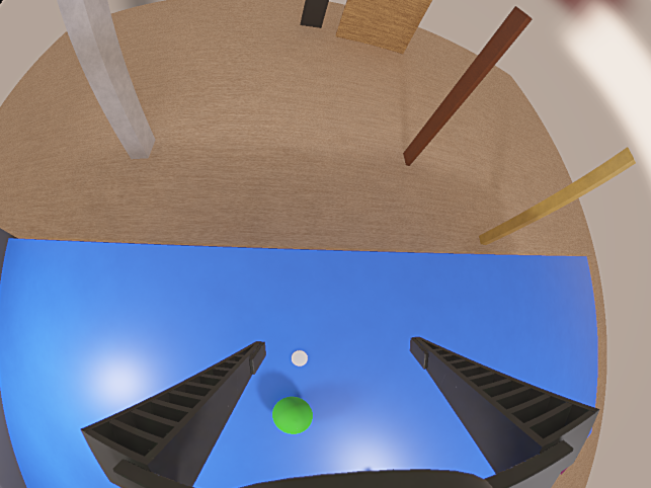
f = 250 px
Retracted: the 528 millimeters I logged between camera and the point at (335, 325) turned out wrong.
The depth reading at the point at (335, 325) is 379 millimeters.
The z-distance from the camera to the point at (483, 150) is 2046 millimeters.
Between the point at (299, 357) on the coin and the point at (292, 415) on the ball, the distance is 92 millimeters.
